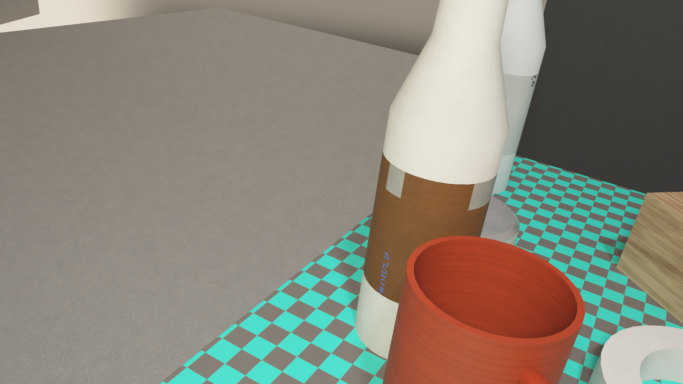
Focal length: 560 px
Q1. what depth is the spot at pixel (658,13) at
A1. about 80.5 cm

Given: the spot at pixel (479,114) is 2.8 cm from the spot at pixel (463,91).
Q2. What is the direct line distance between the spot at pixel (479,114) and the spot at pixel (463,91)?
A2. 2.8 cm

